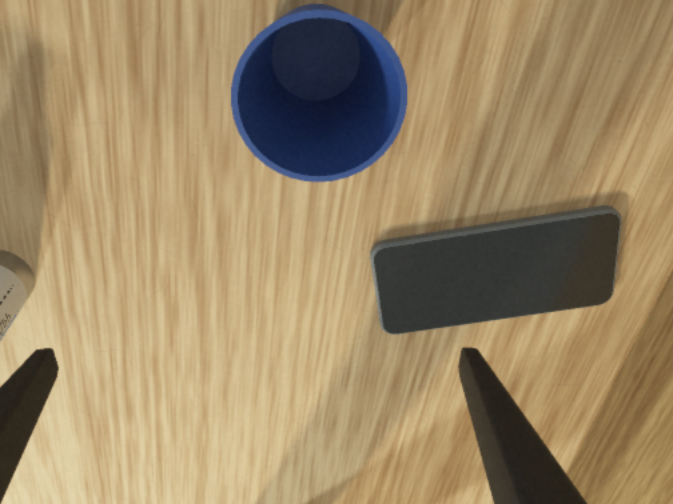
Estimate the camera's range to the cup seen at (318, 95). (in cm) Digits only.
32.6
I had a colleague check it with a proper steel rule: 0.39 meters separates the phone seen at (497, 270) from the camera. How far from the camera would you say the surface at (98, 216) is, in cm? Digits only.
36.4
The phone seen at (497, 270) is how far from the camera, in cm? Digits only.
39
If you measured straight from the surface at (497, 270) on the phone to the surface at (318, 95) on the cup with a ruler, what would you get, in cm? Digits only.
16.3
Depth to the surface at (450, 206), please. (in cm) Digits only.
37.2
